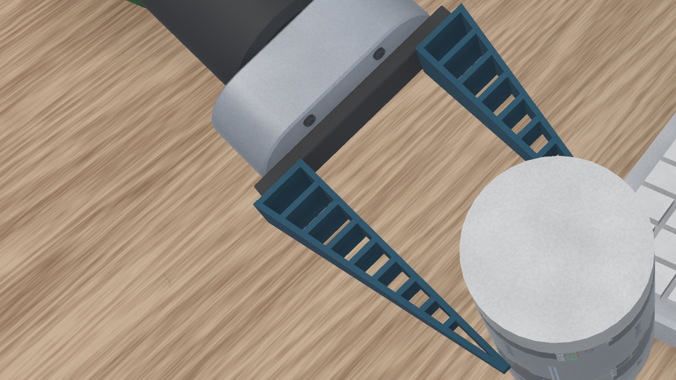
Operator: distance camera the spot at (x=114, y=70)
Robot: about 29 inches
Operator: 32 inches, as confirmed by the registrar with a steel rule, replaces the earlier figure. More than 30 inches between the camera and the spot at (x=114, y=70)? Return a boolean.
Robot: true
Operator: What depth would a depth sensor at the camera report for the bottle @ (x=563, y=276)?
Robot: about 19 inches
